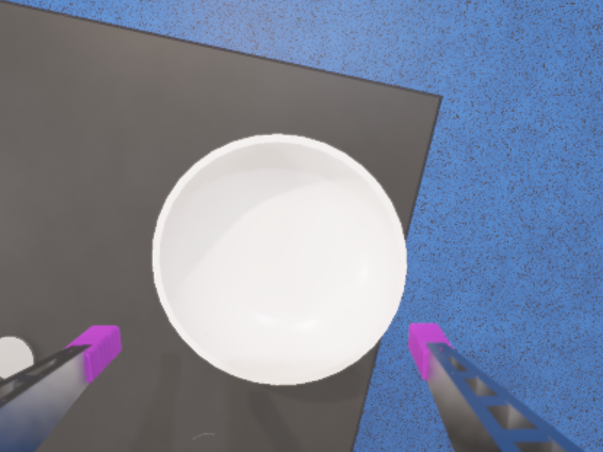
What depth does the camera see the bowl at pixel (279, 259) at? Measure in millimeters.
Its depth is about 192 mm.
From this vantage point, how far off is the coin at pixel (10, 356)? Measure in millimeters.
The depth is 214 mm.
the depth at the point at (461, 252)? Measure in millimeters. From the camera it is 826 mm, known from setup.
826 mm, as you mentioned.
